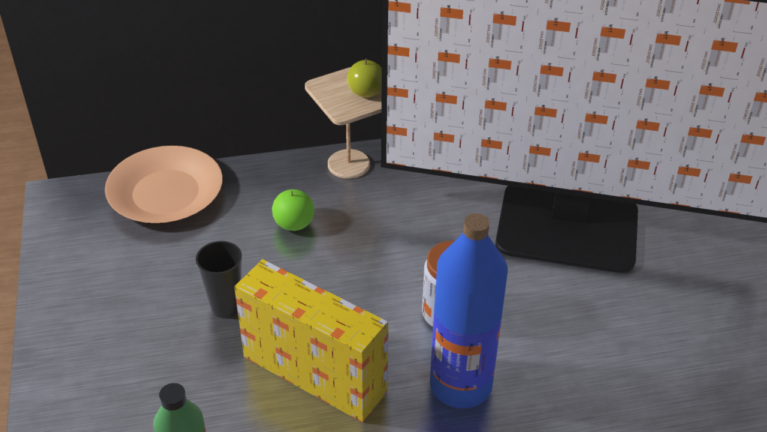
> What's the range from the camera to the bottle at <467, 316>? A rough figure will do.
Approximately 127 centimetres
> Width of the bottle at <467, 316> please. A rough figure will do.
Approximately 8 centimetres
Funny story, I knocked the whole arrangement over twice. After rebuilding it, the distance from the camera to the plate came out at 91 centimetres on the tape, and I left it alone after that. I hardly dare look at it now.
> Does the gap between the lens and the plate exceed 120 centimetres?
Nope
